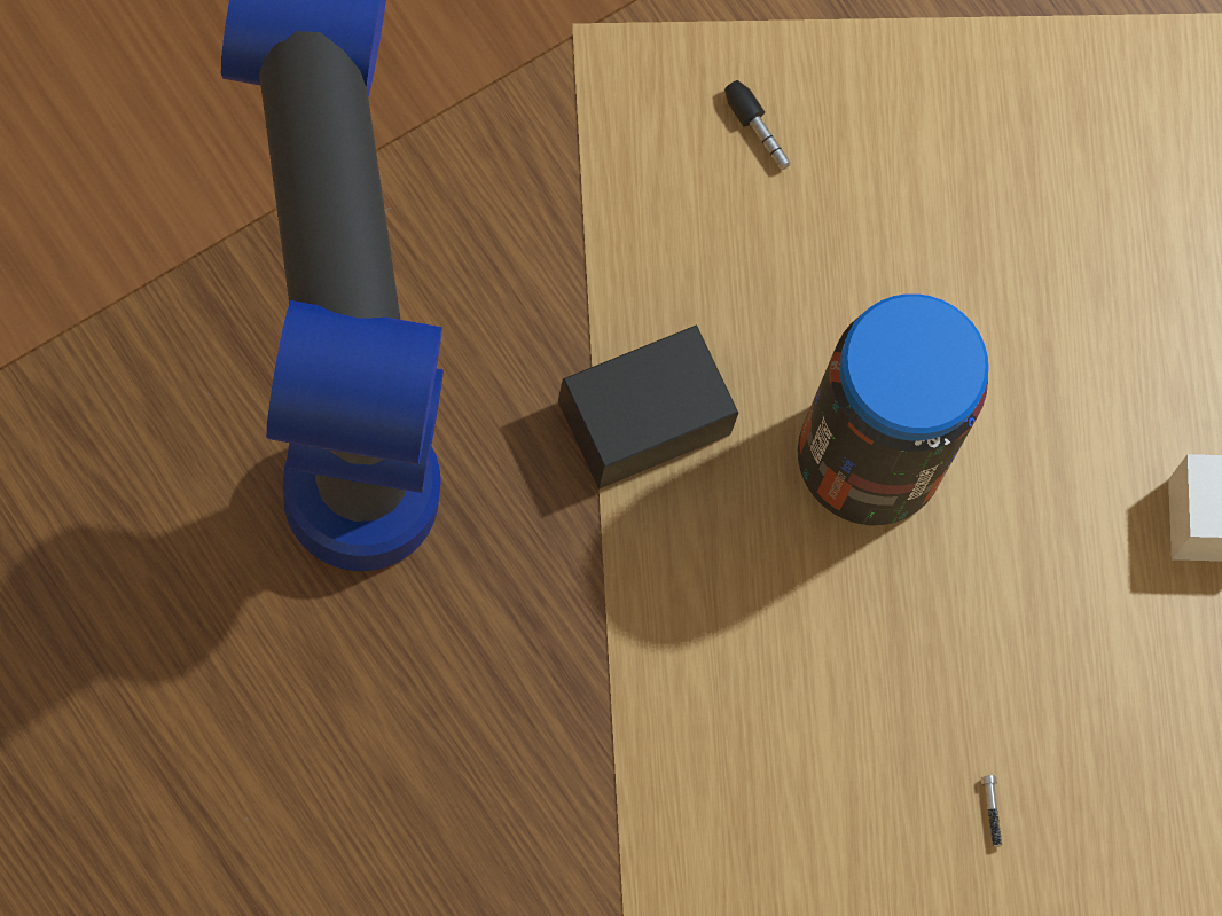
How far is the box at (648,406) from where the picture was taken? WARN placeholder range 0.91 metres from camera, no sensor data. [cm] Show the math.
Physical size ≈ 7.5 cm
Edges: (575, 436), (720, 376)
Apparent size = √((720 - 575)² + (436 - 376)²) = 157 px
Focal length ≈ 3730 px
Distance = focal length · physical size / apparent size = 3730 · 7.5 / 157 = 178.2 cm
